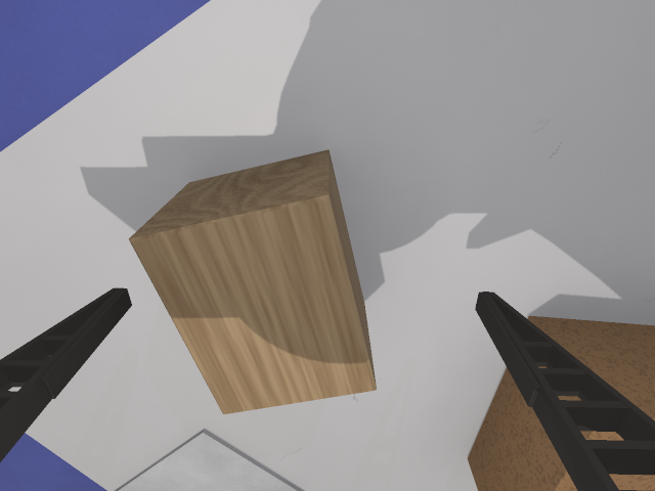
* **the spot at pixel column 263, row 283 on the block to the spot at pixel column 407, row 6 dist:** 0.081 meters
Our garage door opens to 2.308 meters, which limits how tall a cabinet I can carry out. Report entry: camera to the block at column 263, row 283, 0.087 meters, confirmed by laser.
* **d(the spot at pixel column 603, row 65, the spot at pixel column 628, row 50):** 0.007 meters
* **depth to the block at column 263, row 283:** 0.087 meters
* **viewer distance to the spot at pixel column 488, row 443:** 0.165 meters
